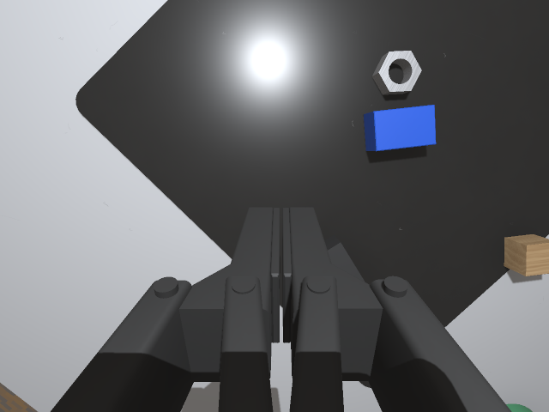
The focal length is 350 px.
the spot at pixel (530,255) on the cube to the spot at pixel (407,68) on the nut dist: 240 mm
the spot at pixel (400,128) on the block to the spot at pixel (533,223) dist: 213 mm
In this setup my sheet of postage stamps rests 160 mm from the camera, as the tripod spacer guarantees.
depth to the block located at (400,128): 343 mm
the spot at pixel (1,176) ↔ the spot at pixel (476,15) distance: 517 mm
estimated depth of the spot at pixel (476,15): 362 mm
